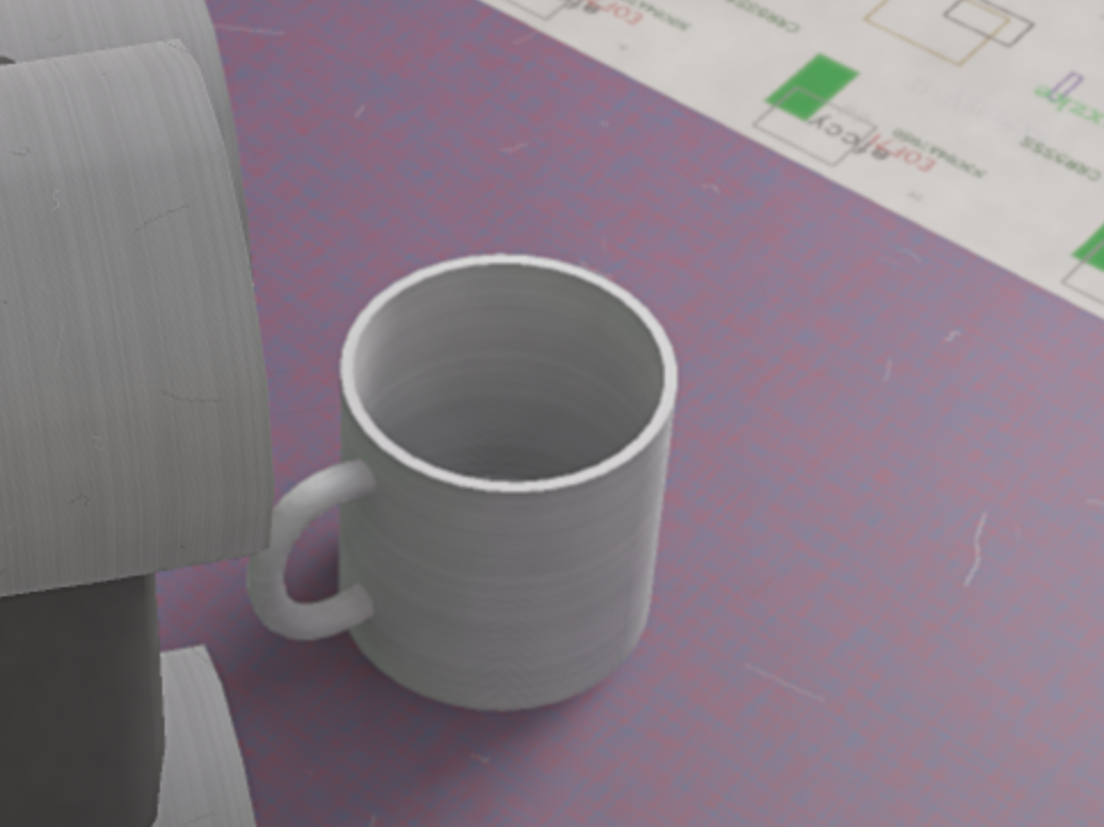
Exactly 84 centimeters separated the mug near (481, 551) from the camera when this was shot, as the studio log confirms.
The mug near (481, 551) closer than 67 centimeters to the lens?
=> no
